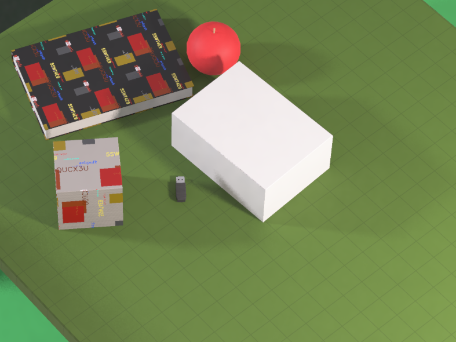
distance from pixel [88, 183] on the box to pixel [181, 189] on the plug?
about 0.16 metres
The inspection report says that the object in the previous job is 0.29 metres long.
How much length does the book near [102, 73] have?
about 0.24 metres
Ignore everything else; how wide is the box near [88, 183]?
about 0.09 metres
